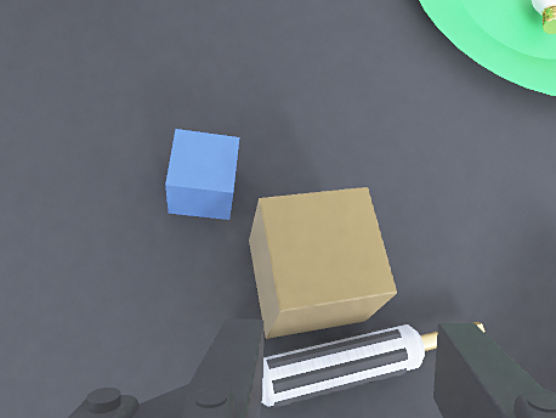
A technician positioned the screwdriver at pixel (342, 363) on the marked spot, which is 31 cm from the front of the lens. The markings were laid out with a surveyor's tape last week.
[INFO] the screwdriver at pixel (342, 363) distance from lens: 31 cm
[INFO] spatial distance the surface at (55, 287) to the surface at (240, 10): 26.4 cm
